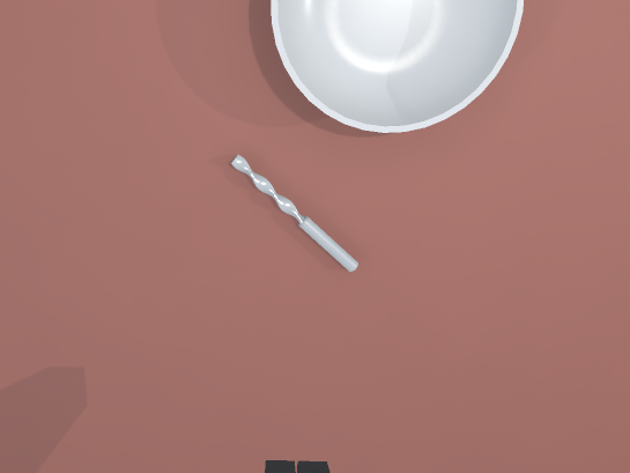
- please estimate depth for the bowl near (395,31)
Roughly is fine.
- 31 cm
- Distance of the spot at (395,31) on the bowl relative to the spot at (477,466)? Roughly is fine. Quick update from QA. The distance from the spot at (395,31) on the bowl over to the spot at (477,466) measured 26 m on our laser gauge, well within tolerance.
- It looks closer to 26 cm, so I'd double-check that 26 m.
